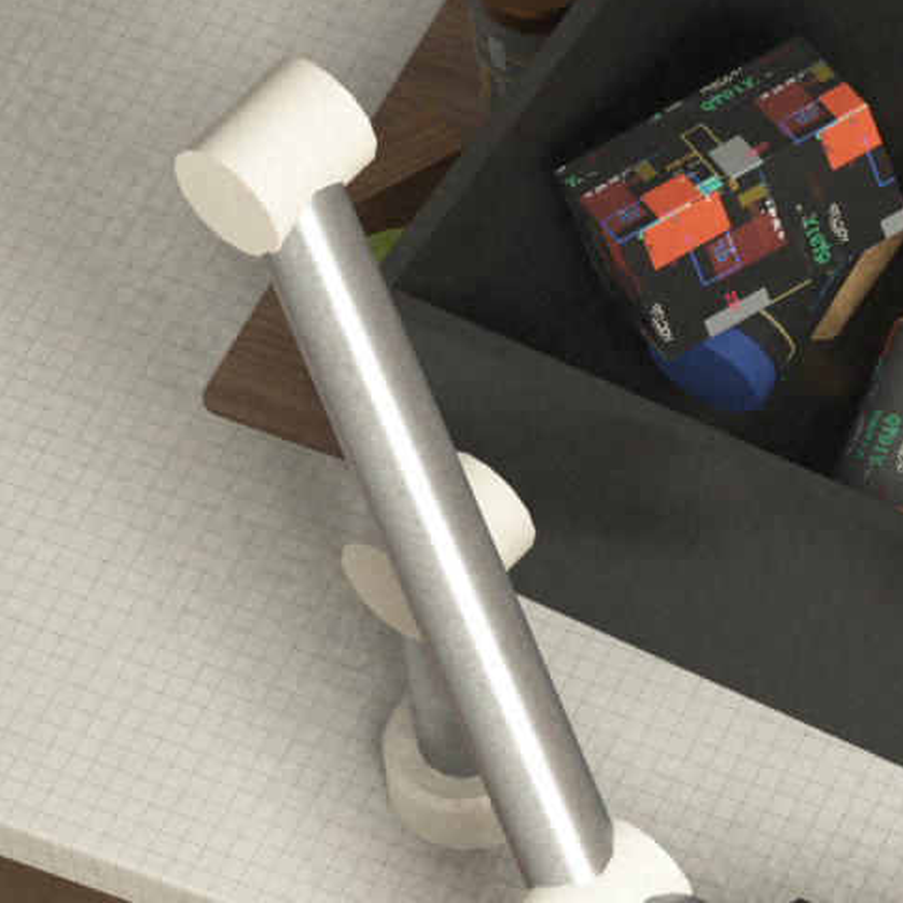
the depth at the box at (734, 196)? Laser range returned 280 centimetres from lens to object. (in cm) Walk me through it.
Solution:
Depth = 280.0 cm (given)
There's nothing to calculate: the depth is 280.0 cm.
